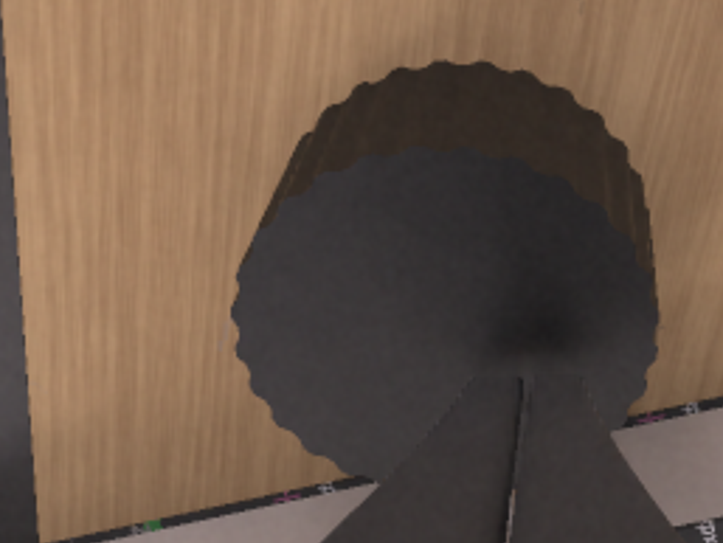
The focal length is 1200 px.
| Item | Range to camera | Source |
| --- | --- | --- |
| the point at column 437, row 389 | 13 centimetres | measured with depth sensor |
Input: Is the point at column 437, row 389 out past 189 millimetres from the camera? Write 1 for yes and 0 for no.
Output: 0
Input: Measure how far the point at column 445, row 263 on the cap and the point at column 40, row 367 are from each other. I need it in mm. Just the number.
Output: 63
